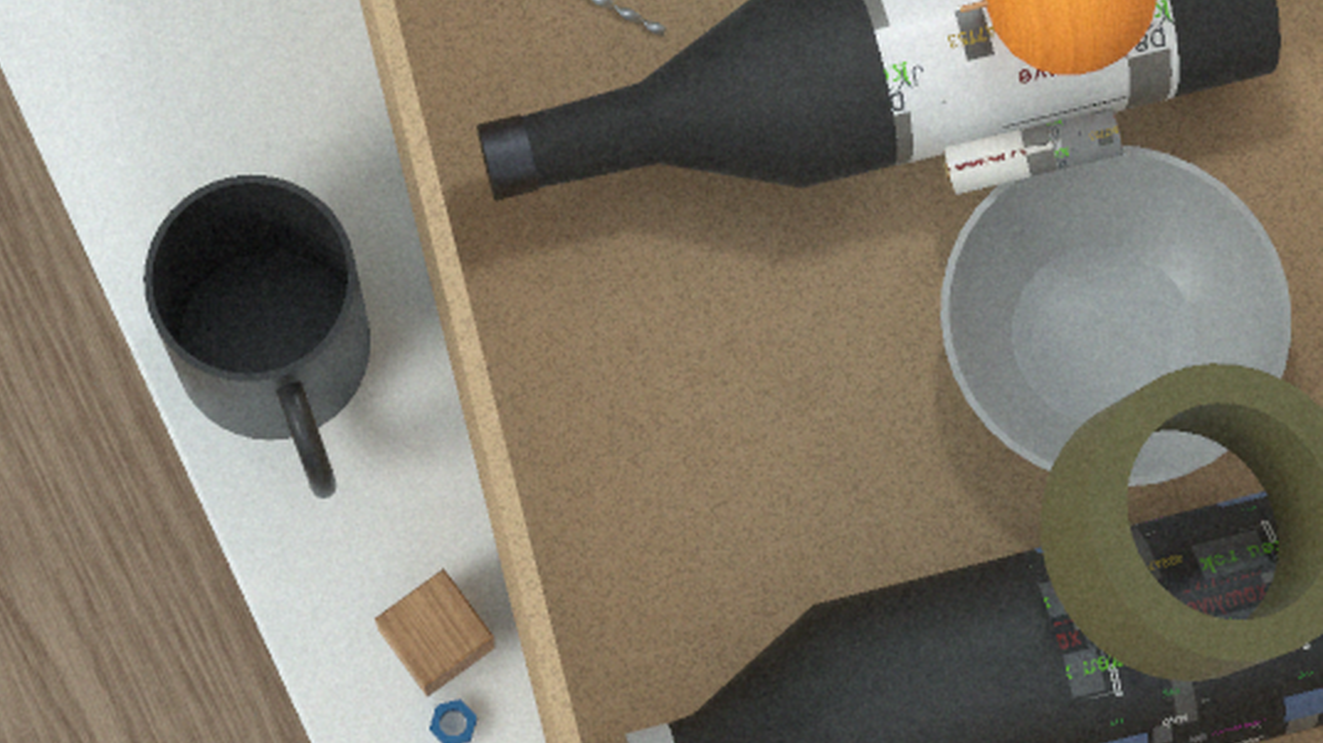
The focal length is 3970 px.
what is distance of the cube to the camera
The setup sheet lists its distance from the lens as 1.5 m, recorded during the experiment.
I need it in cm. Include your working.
Distance = 150.0 cm (from the question)
No estimate is needed, so the answer is 150.0 cm.
